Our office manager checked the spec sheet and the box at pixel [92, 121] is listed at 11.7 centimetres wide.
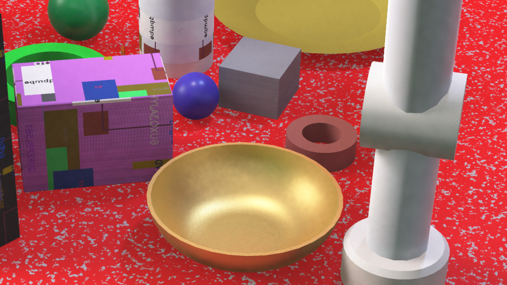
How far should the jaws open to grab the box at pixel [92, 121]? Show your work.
True span = 11.7 cm (given)
Answer: 11.7 cm
